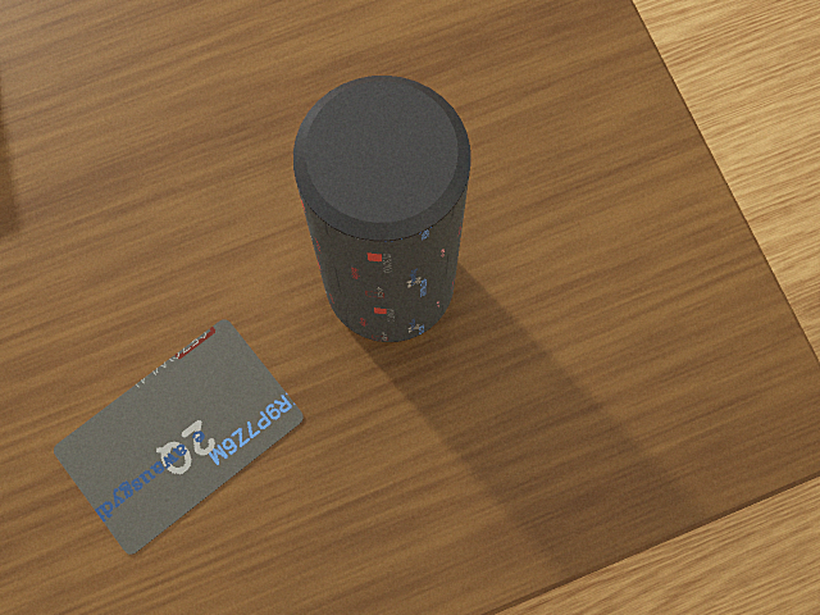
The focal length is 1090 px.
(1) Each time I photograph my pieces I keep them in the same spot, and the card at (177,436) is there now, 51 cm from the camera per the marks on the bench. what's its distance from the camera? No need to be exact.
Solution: 51 cm
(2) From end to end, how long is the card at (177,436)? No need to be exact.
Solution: roughly 10 cm
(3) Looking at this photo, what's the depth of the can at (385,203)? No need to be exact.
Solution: roughly 37 cm
